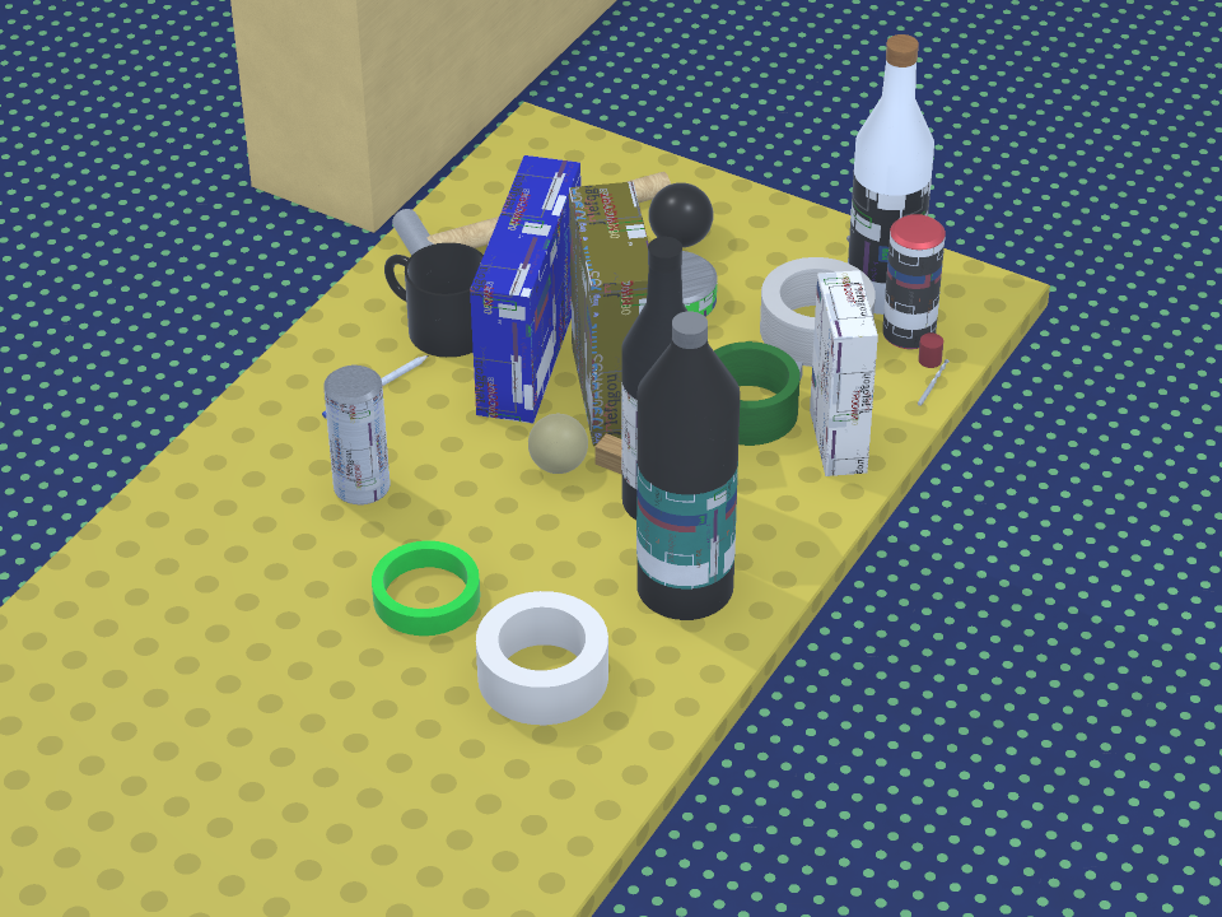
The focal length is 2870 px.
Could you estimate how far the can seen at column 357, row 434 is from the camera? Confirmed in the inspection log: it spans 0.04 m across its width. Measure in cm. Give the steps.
Physical size ≈ 4.0 cm (given)
Opposite edges: (329, 437), (385, 432)
Size in the image = sqrt((385 - 329)^2 + (437 - 432)^2) = 56 px
Distance from the camera = focal length * physical size / size in the image = 2870 * 4.0 / 56 = 205.0 cm
